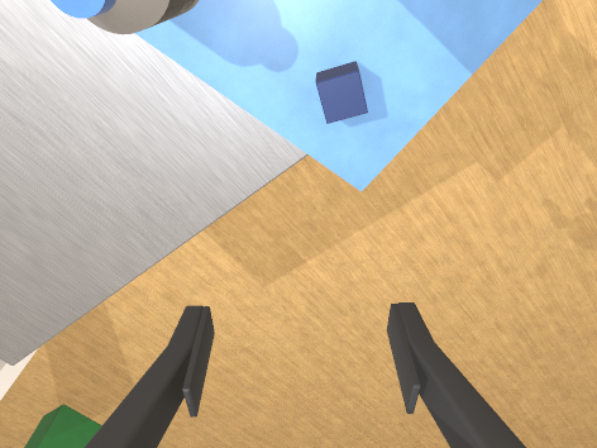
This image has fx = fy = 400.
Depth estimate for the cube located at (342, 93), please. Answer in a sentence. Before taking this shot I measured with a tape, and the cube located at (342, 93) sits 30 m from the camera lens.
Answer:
I think there's been a mix-up: it looks like 30.2 centimetres, not 30 m.
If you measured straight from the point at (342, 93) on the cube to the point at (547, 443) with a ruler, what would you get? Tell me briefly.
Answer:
242.6 centimetres or so.
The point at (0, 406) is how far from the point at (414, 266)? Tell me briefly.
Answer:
I get 219.7 centimetres.
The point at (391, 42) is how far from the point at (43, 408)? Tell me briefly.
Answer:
I get 247.8 centimetres.
